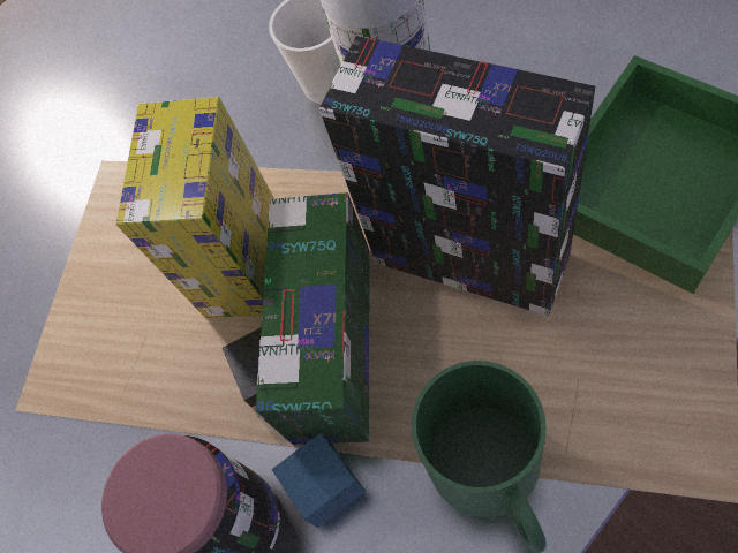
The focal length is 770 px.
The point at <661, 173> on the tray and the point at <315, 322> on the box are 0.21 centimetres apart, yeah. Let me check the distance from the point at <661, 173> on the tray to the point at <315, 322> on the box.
Roughly 31.8 centimetres. The 0.21 centimetres figure must have the wrong number or unit.

